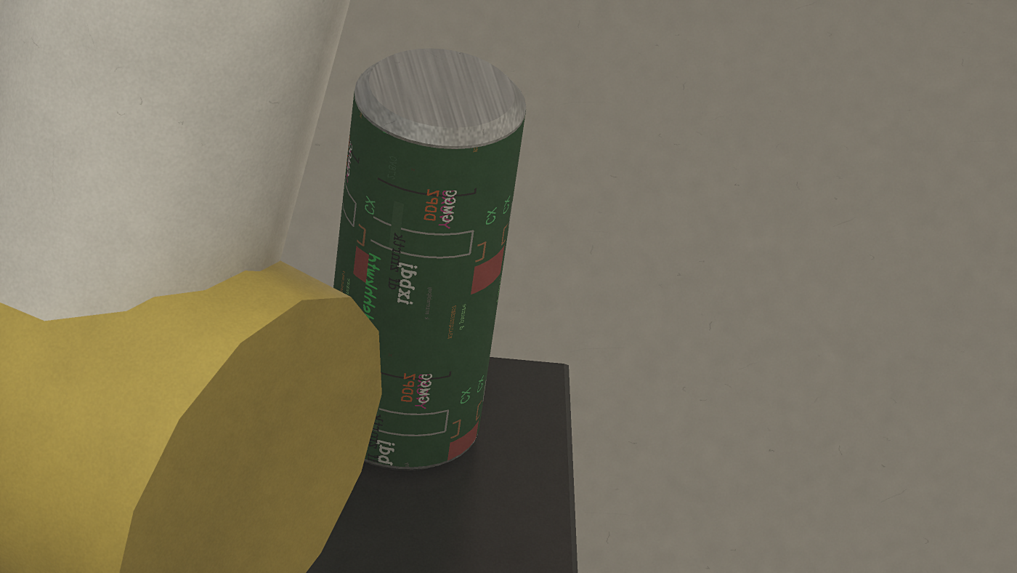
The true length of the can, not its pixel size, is 139 millimetres.
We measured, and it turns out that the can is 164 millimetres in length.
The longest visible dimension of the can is 164 millimetres.
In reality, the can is 62 millimetres wide.
